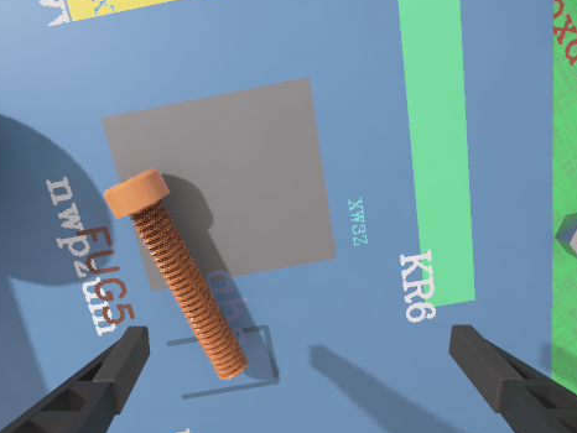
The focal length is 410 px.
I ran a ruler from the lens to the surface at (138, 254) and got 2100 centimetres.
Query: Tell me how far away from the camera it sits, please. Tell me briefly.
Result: About 19.1 centimetres, going by the photo. Is 2100 centimetres a typo?
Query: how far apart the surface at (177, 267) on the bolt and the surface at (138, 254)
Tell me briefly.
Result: It comes to 2.8 centimetres.
